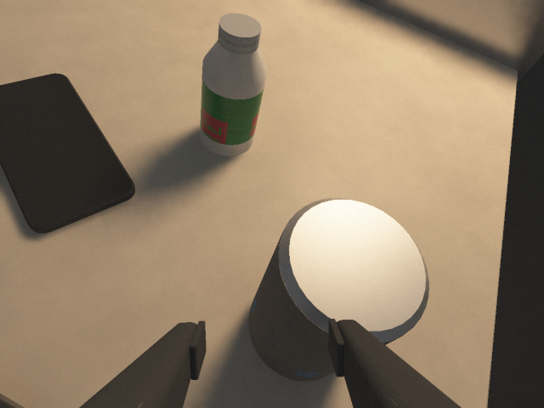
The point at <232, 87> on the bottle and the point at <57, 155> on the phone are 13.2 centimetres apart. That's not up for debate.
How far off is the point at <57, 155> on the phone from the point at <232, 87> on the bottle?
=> 13.2 centimetres.
